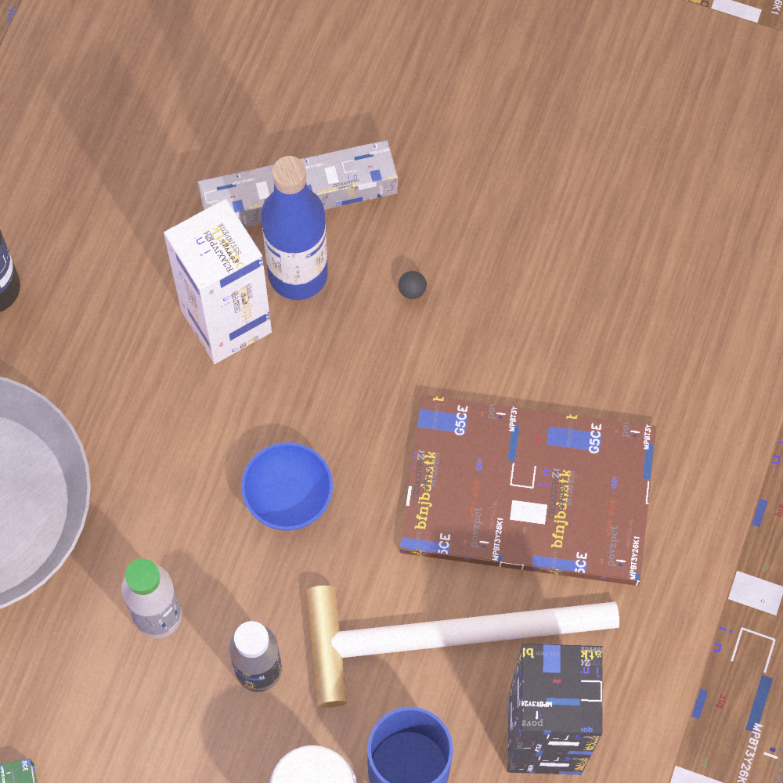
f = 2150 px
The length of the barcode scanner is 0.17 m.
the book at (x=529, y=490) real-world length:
0.23 m.
